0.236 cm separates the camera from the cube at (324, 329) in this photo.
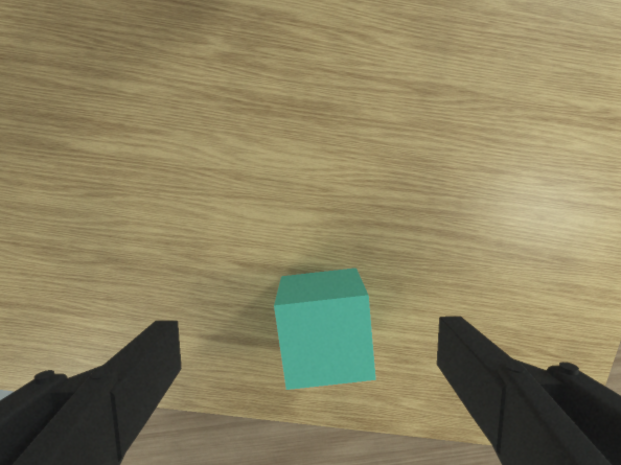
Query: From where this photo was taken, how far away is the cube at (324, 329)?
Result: I think there's been a mix-up: it looks like 0.236 m, not 0.236 cm.
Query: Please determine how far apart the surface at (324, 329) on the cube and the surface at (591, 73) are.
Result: roughly 0.272 m
